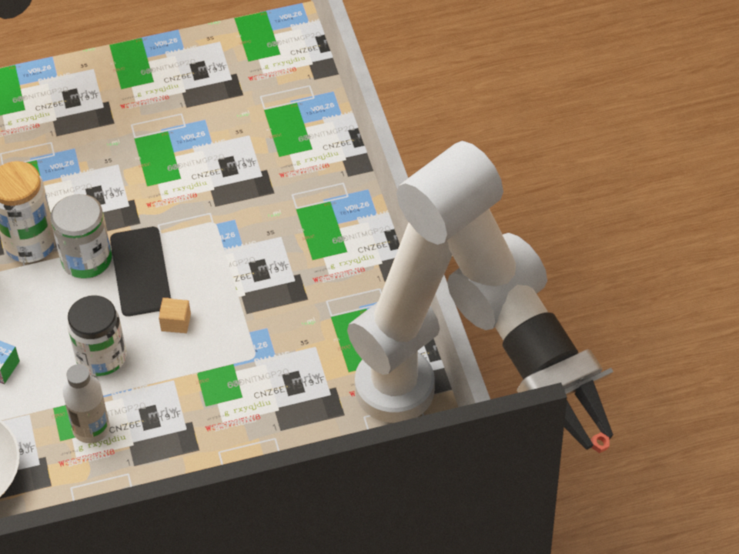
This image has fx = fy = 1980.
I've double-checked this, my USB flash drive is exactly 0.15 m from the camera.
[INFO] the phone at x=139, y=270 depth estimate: 2.84 m
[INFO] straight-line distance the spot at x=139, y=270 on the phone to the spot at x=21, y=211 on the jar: 0.19 m
